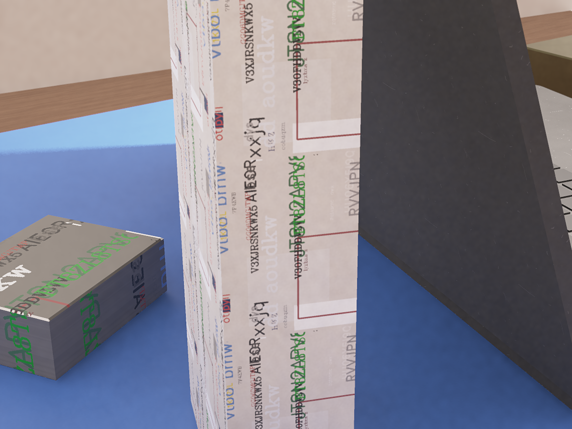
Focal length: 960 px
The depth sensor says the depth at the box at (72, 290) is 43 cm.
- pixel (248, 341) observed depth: 28.2 cm.
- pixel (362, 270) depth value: 51.3 cm.
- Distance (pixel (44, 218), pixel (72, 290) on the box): 8.6 cm.
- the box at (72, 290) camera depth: 43 cm.
